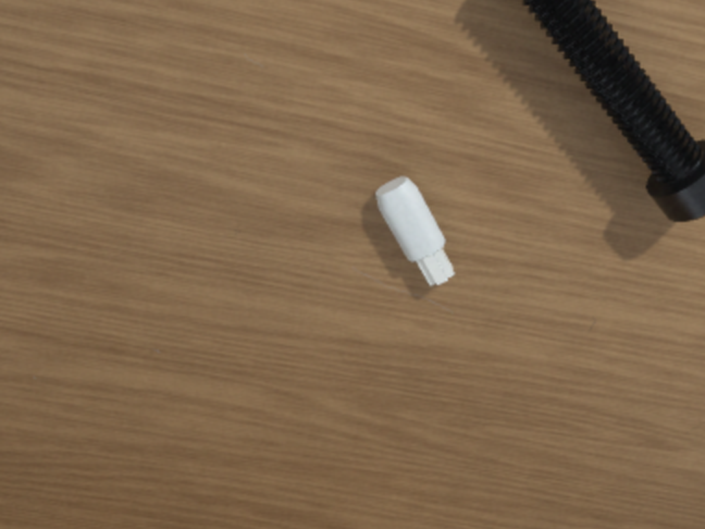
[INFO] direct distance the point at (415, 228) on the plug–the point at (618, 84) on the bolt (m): 0.09
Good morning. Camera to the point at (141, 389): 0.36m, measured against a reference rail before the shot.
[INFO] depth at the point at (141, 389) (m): 0.36
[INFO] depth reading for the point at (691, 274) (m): 0.32
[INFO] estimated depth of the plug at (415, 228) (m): 0.3
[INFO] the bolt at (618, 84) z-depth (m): 0.26
